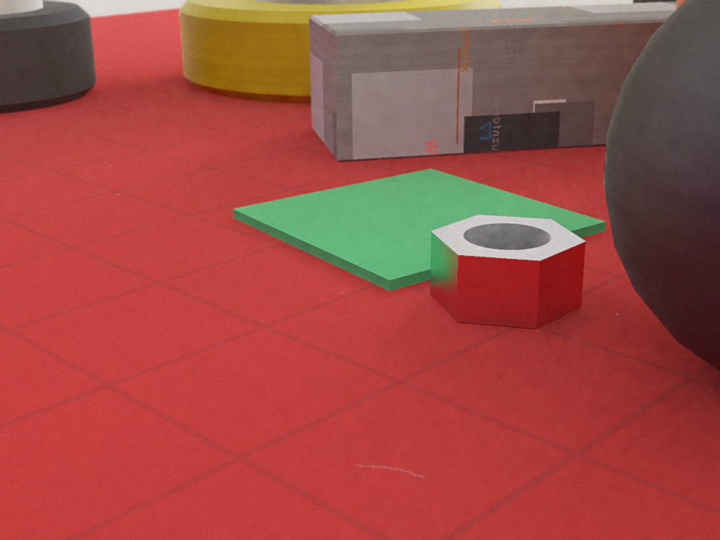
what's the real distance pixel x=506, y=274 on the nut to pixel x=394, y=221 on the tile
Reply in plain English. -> I get 6.2 cm.
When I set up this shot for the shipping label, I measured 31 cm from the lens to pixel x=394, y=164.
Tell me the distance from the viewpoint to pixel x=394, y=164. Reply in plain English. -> 31 cm.
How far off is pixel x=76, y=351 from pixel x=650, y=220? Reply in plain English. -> It comes to 10.2 cm.
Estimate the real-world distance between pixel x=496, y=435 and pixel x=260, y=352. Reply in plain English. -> I get 4.9 cm.
